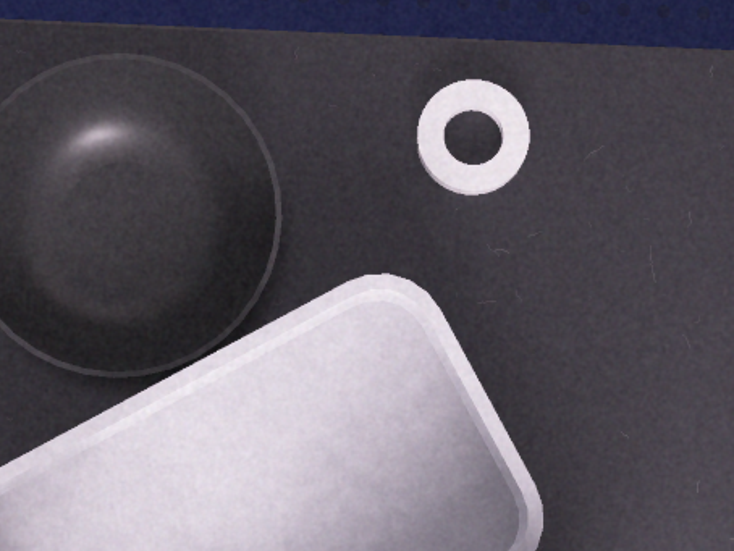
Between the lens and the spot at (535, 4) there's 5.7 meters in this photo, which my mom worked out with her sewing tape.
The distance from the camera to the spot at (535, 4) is 5.7 meters.
